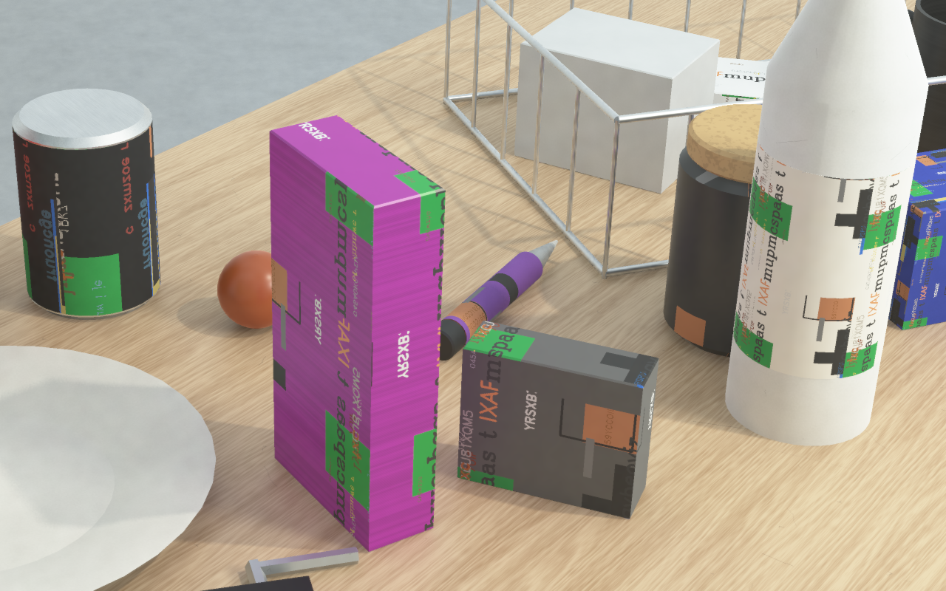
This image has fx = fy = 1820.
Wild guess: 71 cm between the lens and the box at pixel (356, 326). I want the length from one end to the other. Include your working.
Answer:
Depth ≈ 81.9 cm
Edges: (356, 128), (363, 546)
Size in pixels = √((363 − 356)² + (546 − 128)²) = 418 px
Physical size = depth × size in pixels / focal length = 81.9 × 418 / 1820 = 18.8 cm
